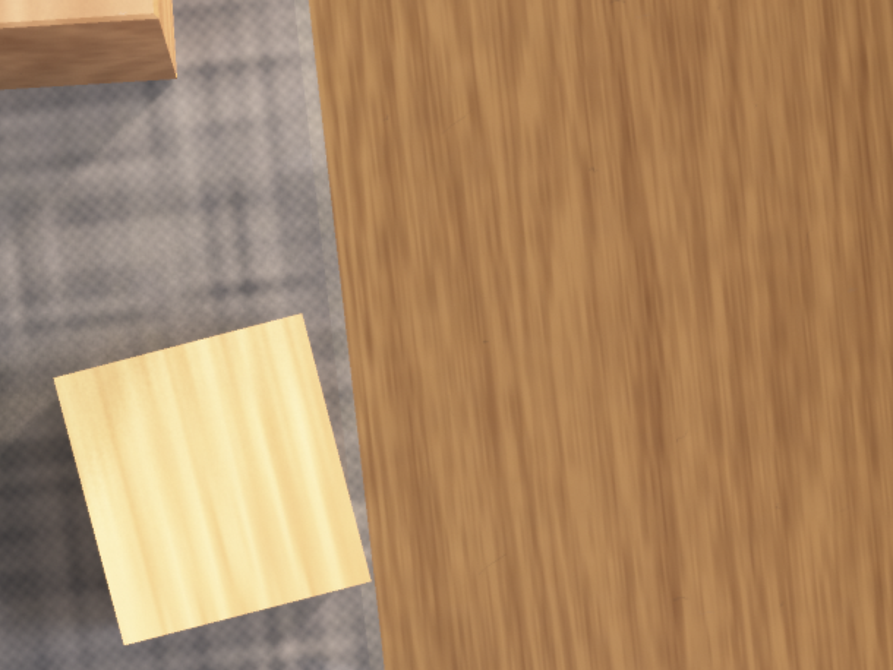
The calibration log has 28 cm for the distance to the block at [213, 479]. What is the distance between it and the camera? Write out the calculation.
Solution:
Depth ≈ 28.0 cm (given)
So the depth is 28.0 cm.
